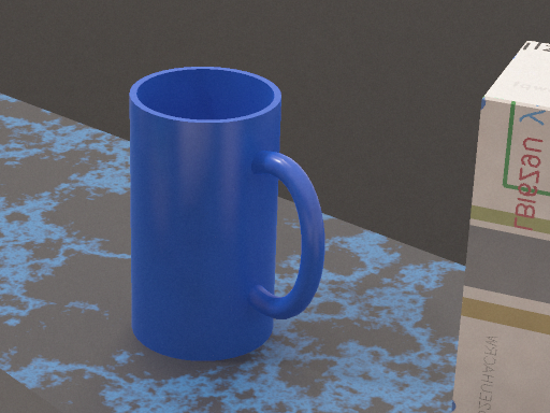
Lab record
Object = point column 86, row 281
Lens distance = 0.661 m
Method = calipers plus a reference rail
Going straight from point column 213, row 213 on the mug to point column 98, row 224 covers 0.145 m.
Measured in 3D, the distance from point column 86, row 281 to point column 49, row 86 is 2.145 m.
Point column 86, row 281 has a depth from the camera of 0.661 m.
